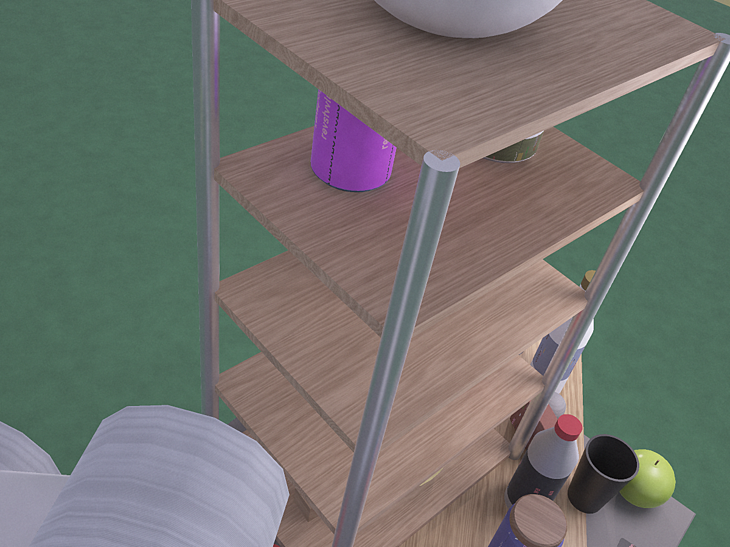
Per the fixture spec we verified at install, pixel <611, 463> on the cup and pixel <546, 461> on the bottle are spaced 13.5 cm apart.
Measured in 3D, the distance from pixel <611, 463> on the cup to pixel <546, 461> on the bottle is 13.5 cm.
